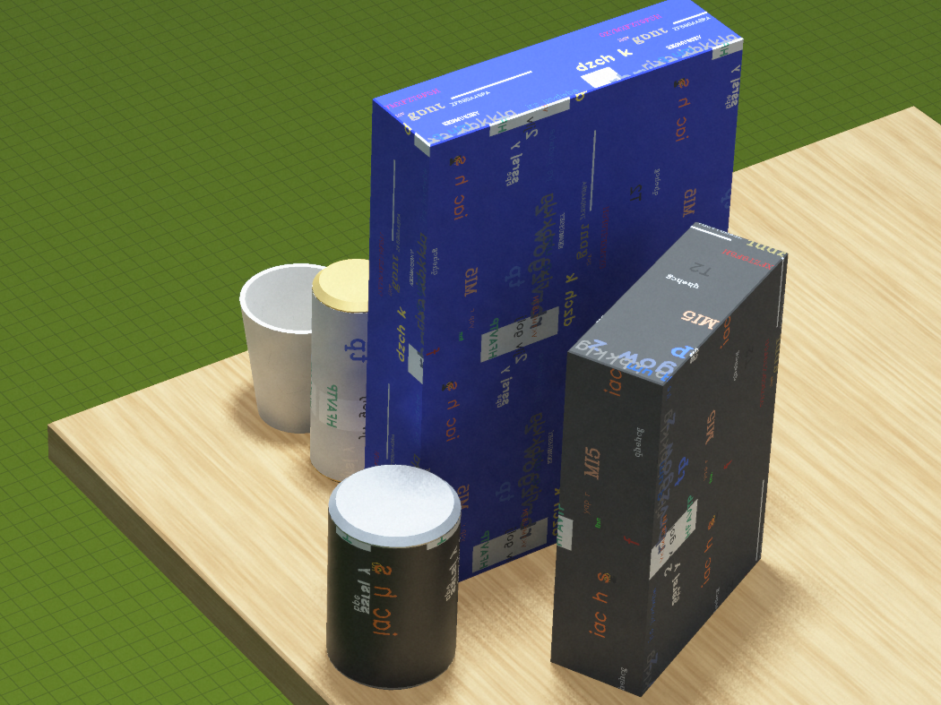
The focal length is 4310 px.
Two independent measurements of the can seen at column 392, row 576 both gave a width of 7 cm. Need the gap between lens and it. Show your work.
Physical size = 7.0 cm (as stated)
Endpoints: (327, 576), (458, 578)
Size in the image = √((458 - 327)² + (578 - 576)²) = 131 px
Distance = focal length × physical size / size in the image = 4310 × 7.0 / 131 = 230.3 cm
